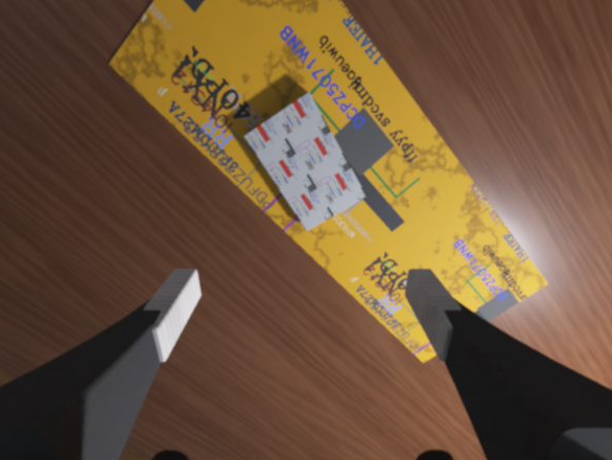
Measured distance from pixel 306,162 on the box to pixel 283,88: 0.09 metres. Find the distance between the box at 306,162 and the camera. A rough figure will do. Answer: Roughly 0.36 metres
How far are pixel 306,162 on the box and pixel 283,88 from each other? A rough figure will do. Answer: 0.09 metres
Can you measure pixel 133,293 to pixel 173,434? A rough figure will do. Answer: Roughly 0.33 metres
